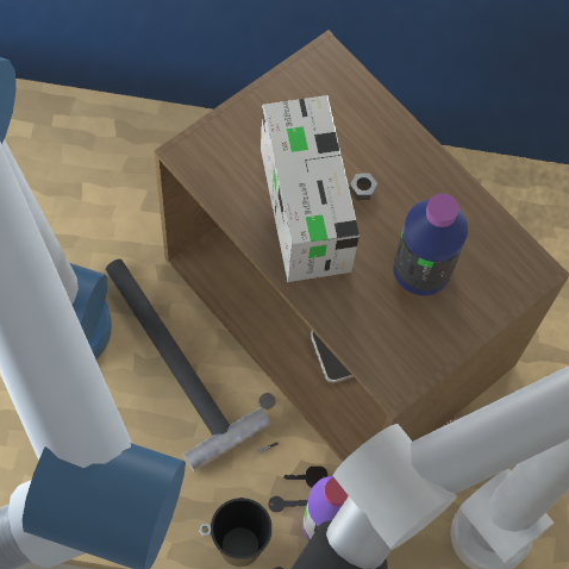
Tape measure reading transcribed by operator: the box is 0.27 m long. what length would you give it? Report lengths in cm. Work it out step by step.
Actual size ≈ 27.0 cm (your figure)
Answer: 27.0 cm
